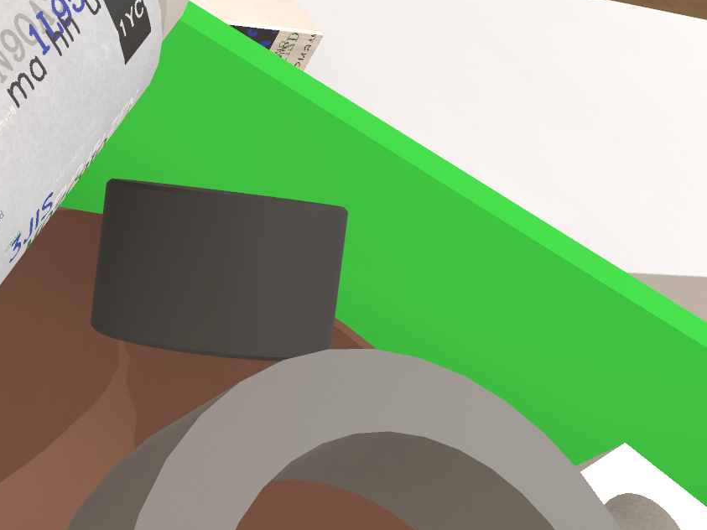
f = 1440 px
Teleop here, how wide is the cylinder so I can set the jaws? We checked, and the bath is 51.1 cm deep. 3 cm
